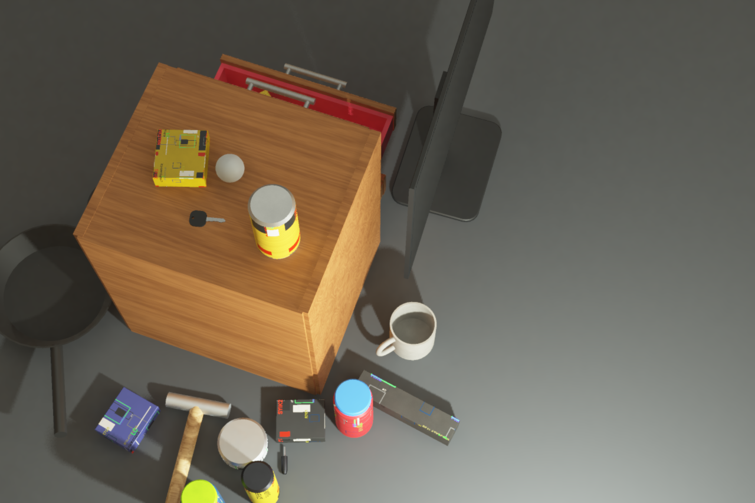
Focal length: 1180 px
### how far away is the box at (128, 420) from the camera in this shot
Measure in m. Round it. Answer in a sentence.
I'd estimate 2 m.

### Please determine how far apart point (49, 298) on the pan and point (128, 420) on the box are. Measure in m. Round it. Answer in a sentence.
I'd say 0.3 m.

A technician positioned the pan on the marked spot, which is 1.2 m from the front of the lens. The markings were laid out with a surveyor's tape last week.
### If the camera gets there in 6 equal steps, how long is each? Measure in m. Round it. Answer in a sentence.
Going by the figure you gave, it's 0.2 m.

